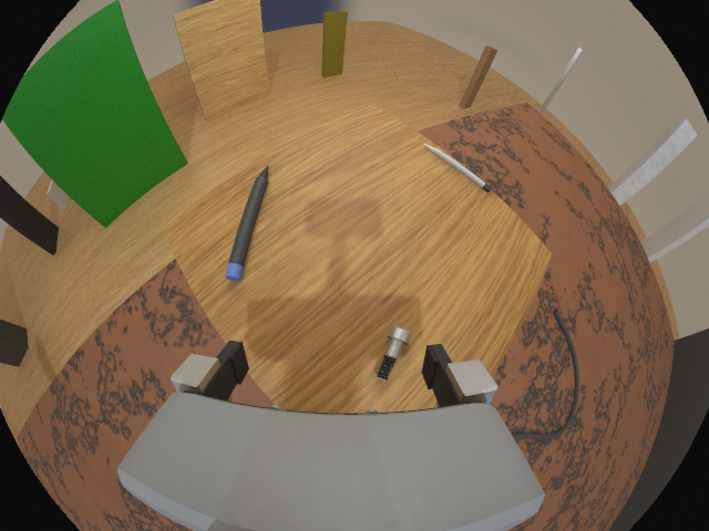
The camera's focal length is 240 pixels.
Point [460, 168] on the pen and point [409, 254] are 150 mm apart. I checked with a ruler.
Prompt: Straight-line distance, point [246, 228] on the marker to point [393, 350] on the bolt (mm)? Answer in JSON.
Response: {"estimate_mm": 164}

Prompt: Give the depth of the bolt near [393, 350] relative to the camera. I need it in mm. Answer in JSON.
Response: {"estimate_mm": 172}

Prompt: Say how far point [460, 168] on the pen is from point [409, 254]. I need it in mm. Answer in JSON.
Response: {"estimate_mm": 150}

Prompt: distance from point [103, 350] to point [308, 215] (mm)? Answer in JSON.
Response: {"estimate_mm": 287}

